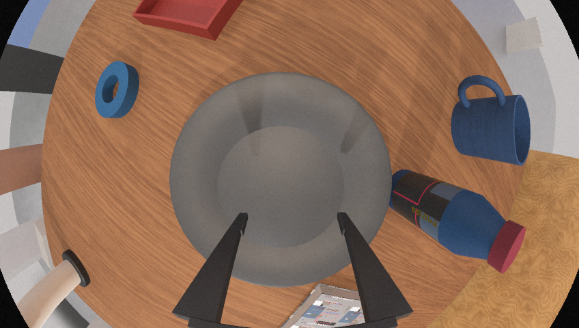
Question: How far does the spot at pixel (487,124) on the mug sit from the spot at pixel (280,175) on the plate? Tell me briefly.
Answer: Somewhere around 221 millimeters.

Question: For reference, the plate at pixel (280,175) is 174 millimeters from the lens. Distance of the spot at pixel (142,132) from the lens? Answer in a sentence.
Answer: The depth is 164 millimeters.

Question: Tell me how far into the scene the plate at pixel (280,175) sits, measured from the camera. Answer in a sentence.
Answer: No need to estimate: it's 174 millimeters.

